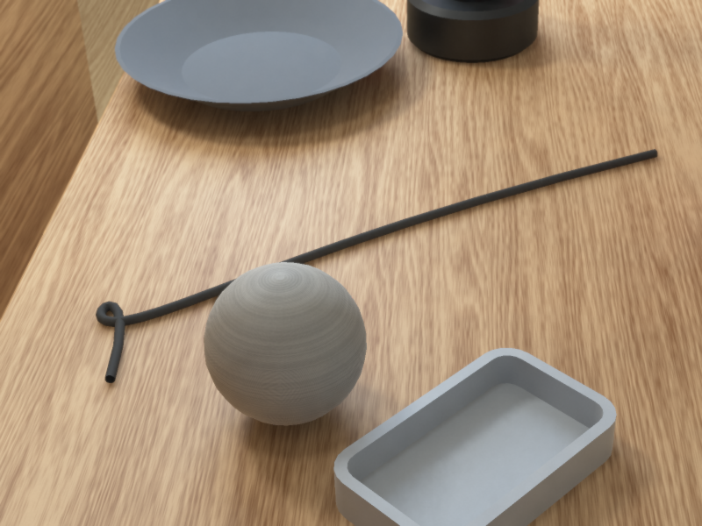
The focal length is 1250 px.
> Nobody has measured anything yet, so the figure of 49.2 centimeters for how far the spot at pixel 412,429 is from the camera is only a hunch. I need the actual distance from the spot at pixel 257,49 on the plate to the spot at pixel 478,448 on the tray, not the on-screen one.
Approximately 39.1 centimeters
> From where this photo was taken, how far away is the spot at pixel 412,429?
Approximately 50.3 centimeters
